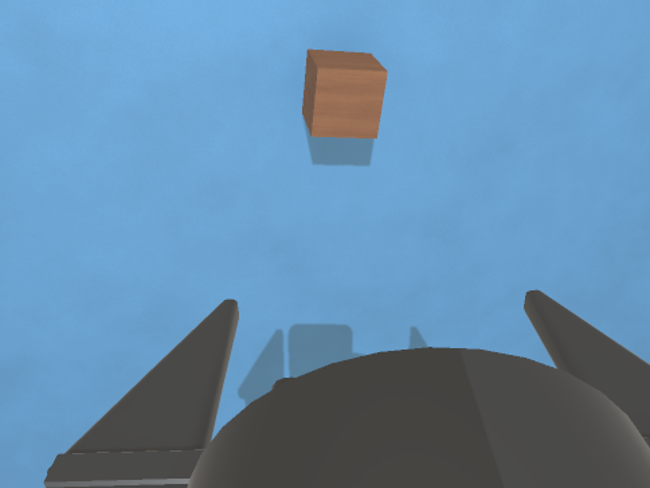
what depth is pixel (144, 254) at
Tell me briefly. Approximately 261 mm.
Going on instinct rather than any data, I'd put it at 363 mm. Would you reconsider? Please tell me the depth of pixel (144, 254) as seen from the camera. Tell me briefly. Estimated at 261 mm.
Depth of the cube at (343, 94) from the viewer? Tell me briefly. Looks like 208 mm.
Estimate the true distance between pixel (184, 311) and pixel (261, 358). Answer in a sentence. The distance is about 53 mm.
